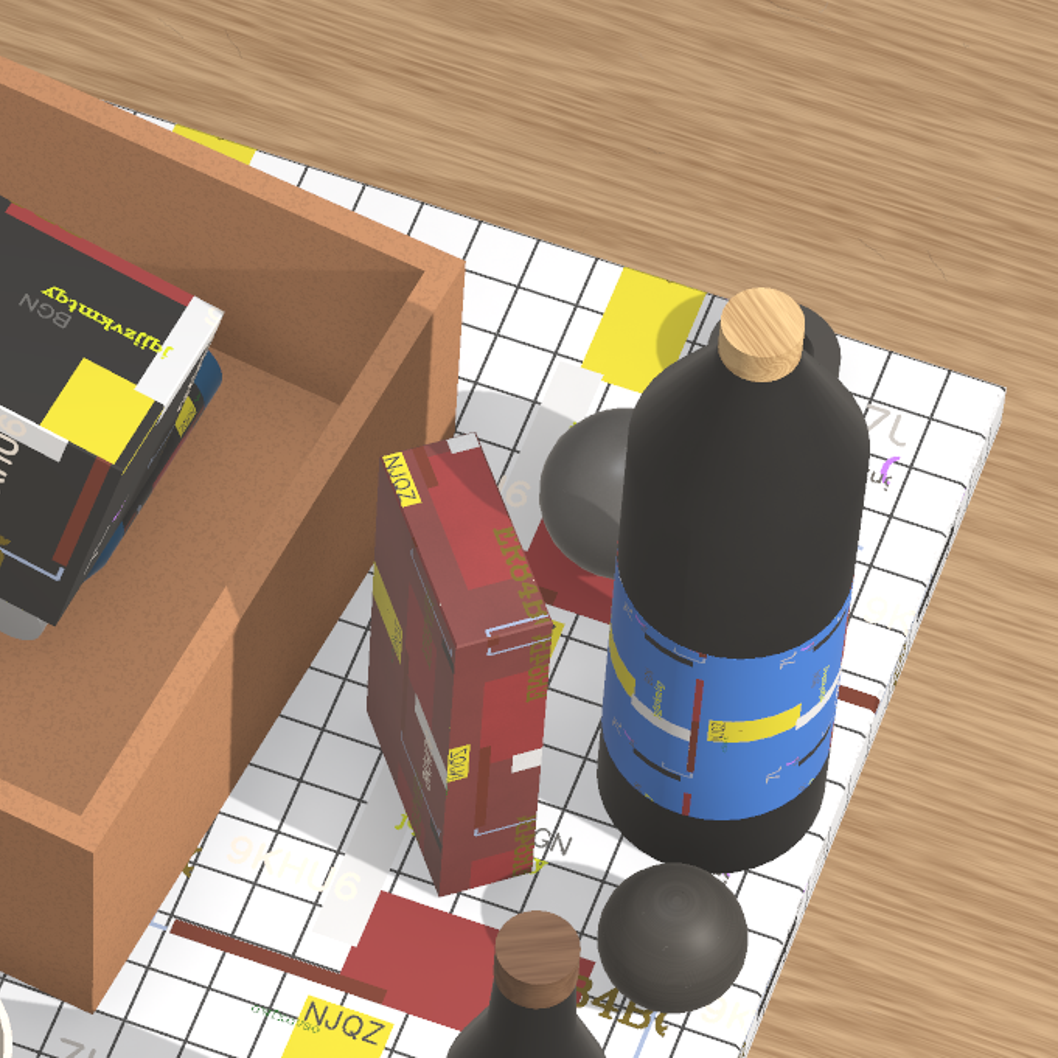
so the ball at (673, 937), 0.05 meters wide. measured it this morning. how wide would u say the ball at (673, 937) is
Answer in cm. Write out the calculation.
True span = 5.0 cm, as given
There's nothing to calculate: the width is 5.0 cm.
